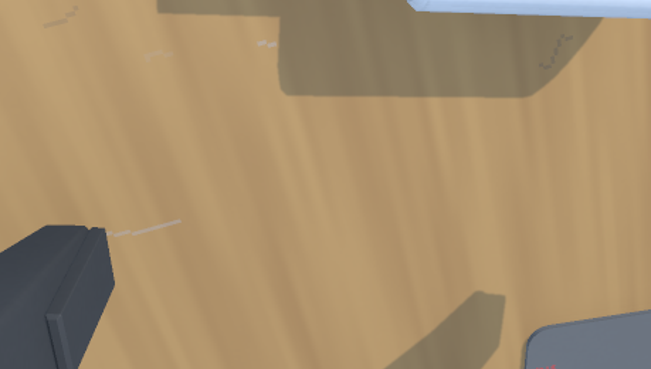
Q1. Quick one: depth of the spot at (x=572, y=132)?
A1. About 0.117 meters.

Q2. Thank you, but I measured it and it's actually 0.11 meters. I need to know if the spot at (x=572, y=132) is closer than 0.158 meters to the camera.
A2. Yes.

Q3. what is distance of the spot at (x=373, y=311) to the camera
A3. About 0.12 meters.

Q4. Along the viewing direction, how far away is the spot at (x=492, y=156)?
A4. About 0.11 meters.

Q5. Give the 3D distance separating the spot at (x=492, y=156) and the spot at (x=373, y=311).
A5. About 0.027 meters.

